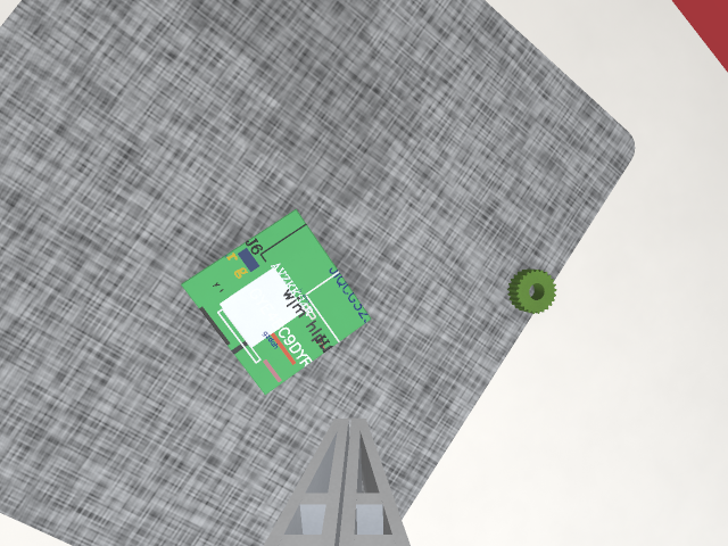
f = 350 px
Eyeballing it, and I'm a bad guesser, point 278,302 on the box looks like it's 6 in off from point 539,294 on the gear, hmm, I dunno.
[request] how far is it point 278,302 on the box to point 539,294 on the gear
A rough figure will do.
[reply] They're about 9 in apart.
